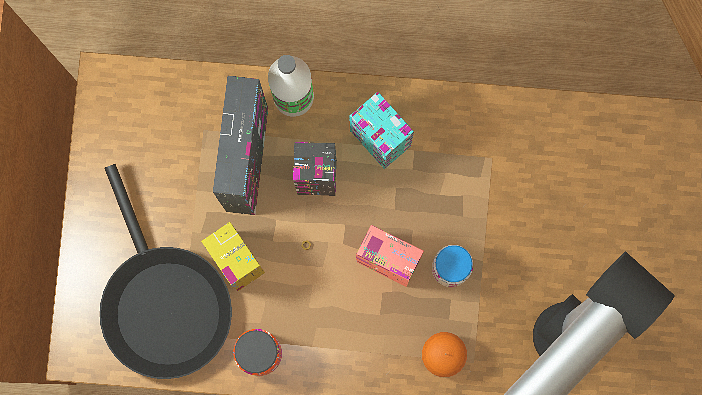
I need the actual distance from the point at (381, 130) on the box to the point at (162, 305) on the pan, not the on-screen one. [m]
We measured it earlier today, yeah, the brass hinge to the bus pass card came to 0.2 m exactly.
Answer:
Approximately 0.5 m.
